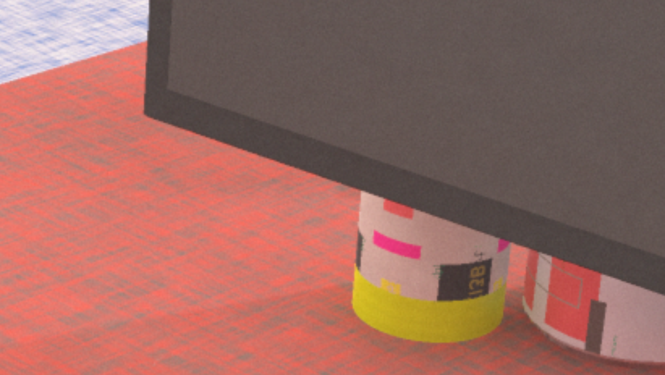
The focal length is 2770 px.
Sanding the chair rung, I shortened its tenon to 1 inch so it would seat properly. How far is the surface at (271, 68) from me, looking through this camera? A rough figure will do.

32 inches.

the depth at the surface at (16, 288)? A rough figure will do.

36 inches.

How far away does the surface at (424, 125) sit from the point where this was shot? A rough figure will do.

31 inches.

